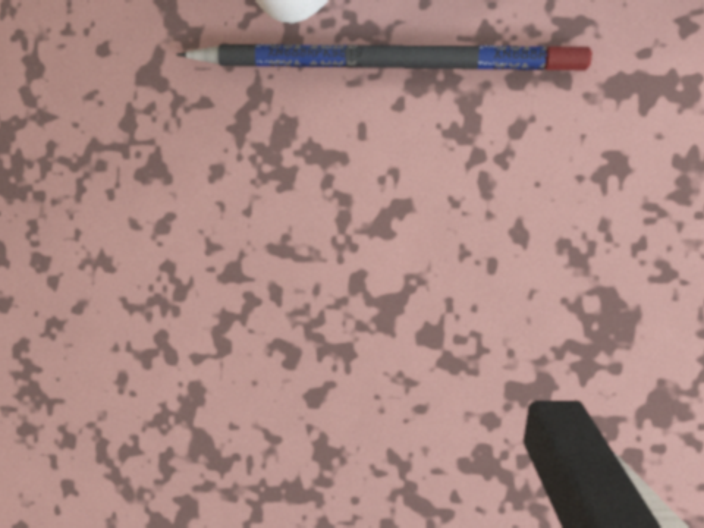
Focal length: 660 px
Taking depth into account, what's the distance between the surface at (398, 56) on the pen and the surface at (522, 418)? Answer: It's about 13.2 centimeters.
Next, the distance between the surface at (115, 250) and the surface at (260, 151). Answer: Somewhere around 6.9 centimeters.
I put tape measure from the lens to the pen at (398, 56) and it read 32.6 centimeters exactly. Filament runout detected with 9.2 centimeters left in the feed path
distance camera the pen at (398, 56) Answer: It's 32.6 centimeters.
